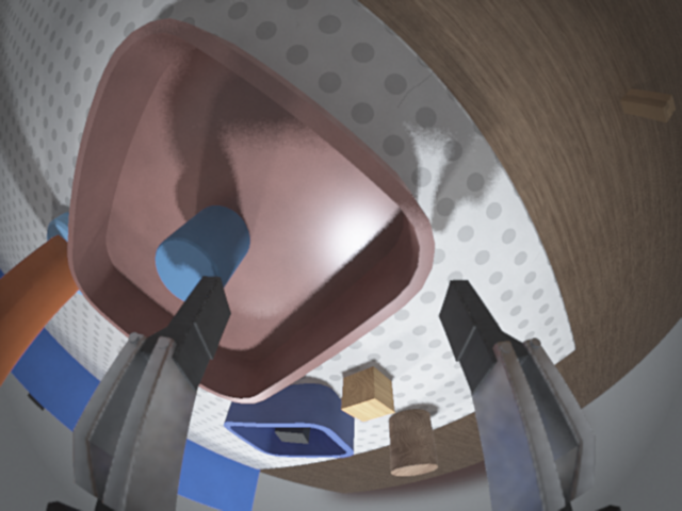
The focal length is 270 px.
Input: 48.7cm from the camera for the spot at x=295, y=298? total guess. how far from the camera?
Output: ~18.4cm
